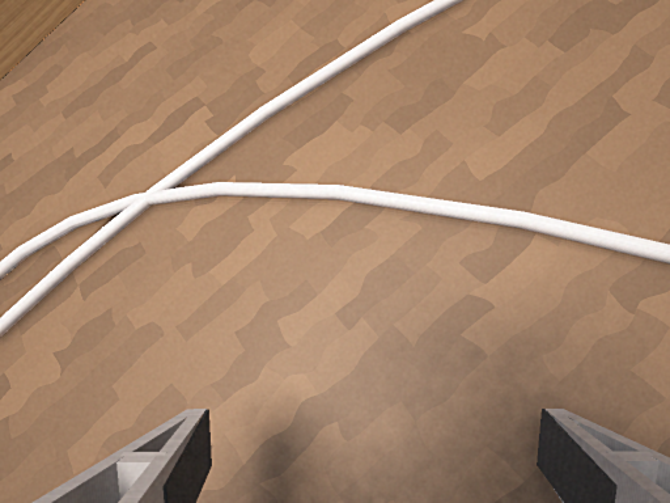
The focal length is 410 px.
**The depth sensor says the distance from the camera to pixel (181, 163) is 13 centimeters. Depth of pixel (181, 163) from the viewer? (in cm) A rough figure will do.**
13 centimeters

